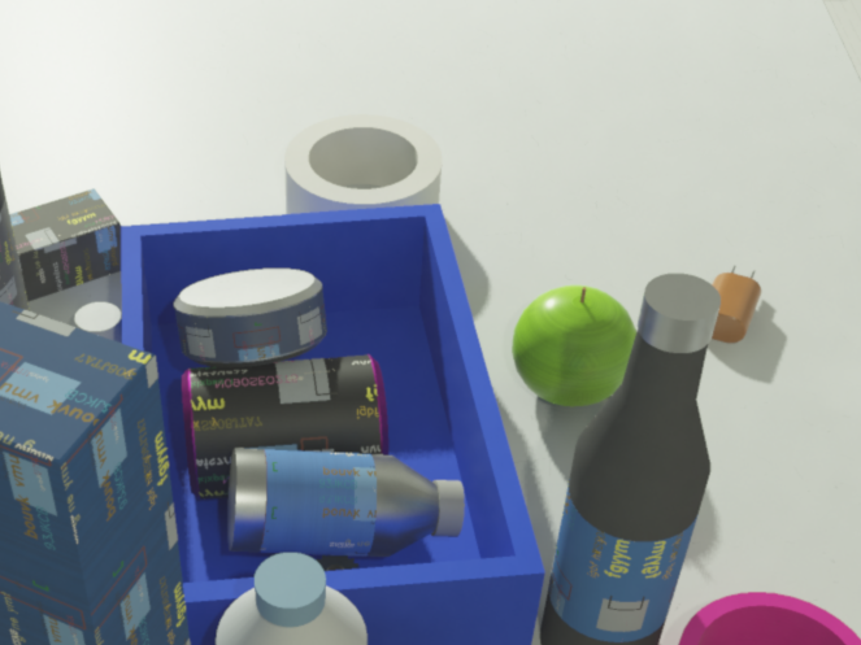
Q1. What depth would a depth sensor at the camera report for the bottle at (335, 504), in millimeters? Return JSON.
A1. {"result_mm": 687}

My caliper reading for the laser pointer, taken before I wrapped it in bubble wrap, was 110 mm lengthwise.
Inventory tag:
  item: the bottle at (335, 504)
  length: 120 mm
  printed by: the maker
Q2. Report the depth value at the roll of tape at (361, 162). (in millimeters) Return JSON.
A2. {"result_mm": 950}

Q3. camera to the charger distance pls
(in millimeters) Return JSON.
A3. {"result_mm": 831}

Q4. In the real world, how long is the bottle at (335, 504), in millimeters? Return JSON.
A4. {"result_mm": 120}

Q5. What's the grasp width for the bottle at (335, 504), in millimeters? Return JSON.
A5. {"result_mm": 50}

